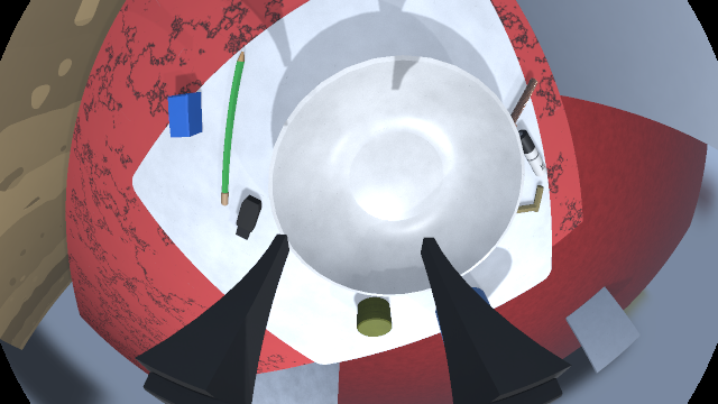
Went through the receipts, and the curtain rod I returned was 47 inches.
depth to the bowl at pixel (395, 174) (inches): 8
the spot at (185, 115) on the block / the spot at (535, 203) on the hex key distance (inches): 13
